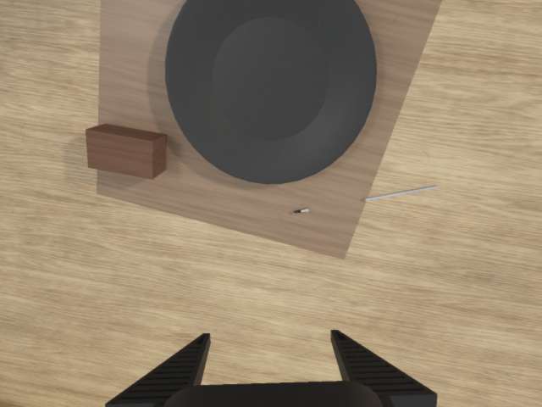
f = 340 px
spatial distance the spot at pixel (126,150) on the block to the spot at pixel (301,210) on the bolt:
0.209 m
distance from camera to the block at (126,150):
0.369 m
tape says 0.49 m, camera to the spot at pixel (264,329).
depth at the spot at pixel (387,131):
0.364 m
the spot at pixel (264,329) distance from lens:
0.49 m
